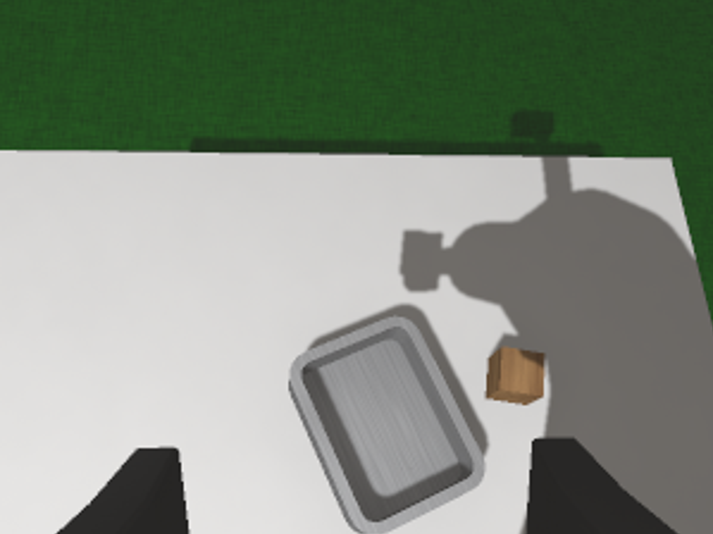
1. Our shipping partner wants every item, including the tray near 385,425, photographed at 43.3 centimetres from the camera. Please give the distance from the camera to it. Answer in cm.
about 37.7 centimetres
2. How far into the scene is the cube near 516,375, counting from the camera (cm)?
about 37.5 centimetres
